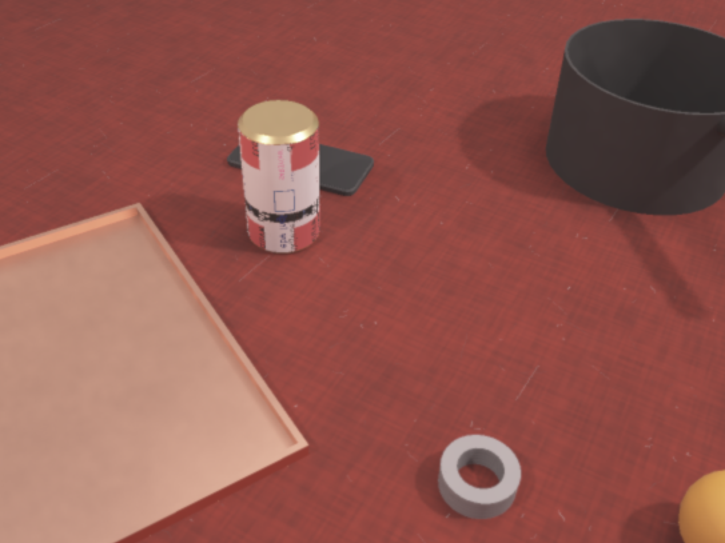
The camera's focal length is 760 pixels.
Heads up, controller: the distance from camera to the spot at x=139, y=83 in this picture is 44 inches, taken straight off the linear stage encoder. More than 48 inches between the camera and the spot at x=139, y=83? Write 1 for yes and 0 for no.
0
